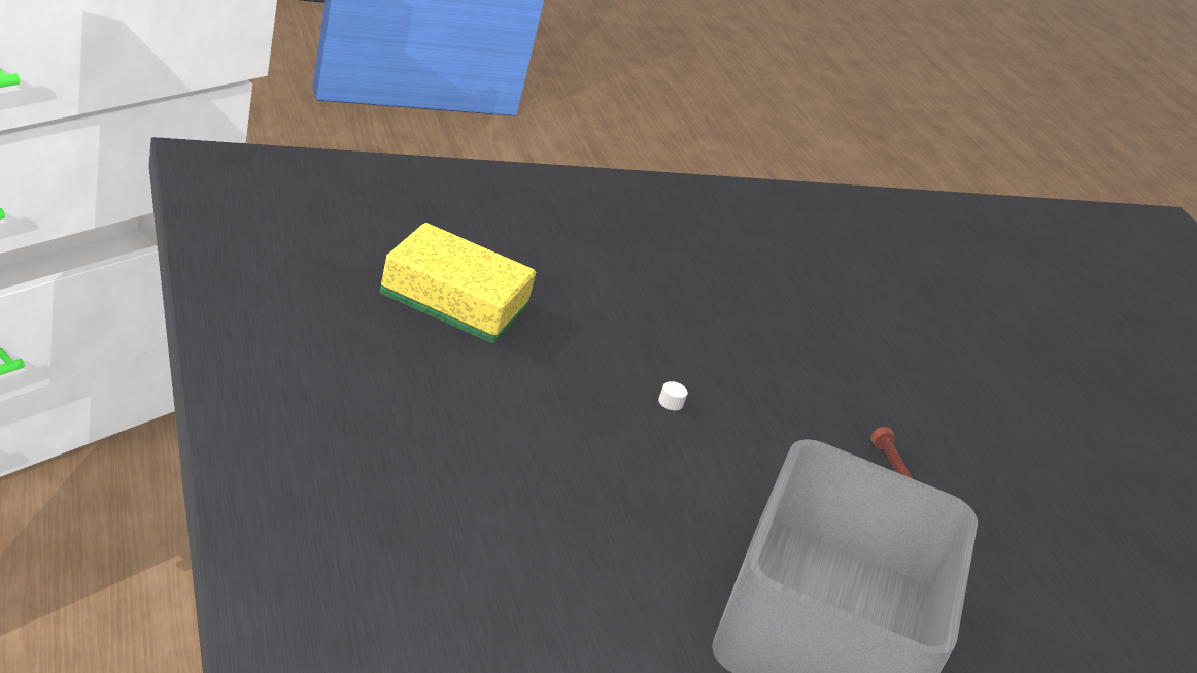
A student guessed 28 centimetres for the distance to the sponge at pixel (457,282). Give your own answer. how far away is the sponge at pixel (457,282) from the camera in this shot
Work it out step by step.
True size ≈ 10.2 cm
Endpoints: (389, 252), (523, 311)
Size in pixels = √((523 − 389)² + (311 − 252)²) = 146 px
Focal length ≈ 1460 px
Distance = focal length × true size ÷ size in pixels = 1460 × 10.2 ÷ 146 = 102.0 cm
